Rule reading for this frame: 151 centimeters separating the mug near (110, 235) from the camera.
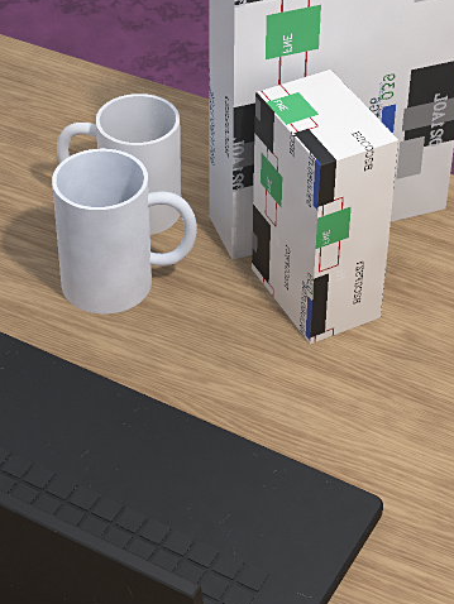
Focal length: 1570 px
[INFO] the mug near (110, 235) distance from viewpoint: 151 centimeters.
